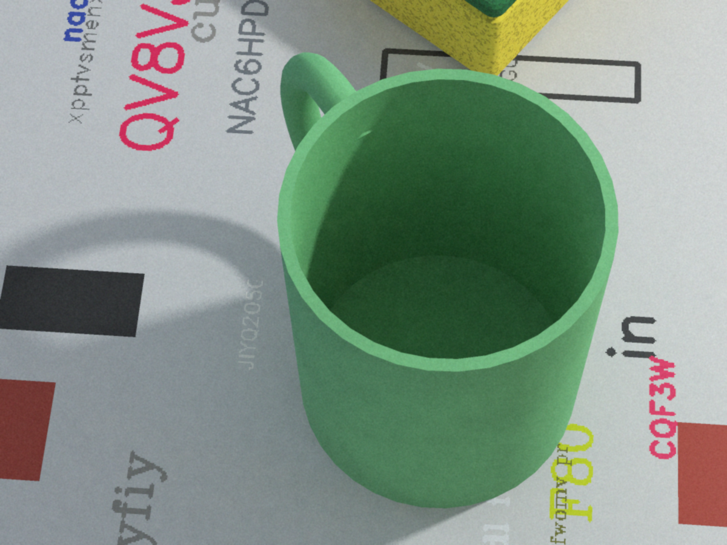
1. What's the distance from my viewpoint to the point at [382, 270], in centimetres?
48.1
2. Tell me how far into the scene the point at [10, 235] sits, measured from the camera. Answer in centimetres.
49.3
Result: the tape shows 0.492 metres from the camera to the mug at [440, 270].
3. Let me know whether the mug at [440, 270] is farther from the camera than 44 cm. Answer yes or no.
yes
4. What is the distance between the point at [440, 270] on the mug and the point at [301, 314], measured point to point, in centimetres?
10.6
